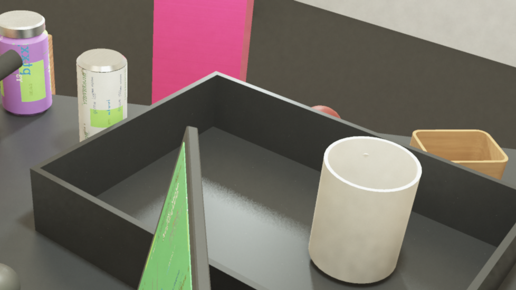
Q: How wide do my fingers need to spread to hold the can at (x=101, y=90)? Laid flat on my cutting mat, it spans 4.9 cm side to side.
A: 4.9 cm
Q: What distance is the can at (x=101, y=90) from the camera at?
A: 75 cm
